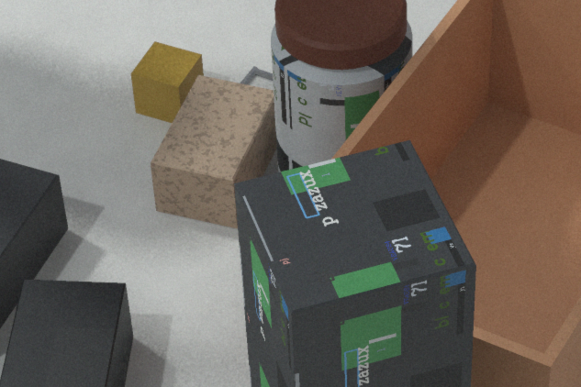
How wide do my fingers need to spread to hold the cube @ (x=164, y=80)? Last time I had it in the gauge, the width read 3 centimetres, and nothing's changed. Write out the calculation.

Physical size ≈ 3.0 cm (from the question)
Answer: 3.0 cm
